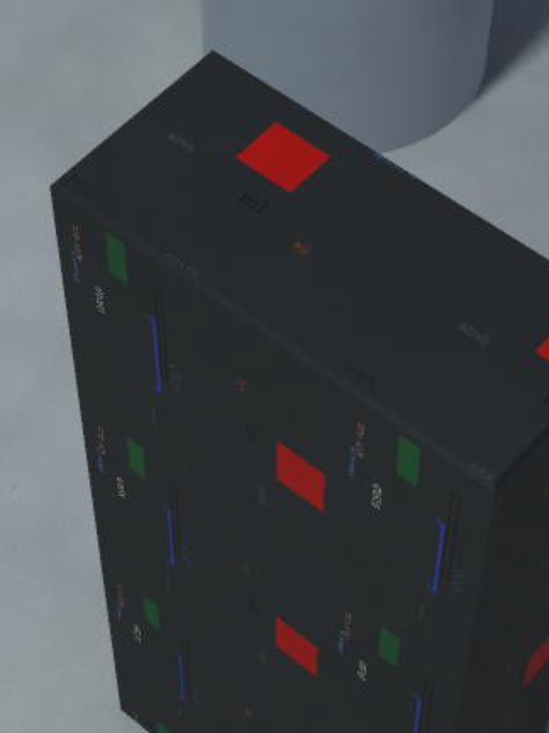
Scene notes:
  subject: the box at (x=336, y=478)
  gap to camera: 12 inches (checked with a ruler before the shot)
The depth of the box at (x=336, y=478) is 12 inches.
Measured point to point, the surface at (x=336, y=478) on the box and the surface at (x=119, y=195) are 2 inches apart.
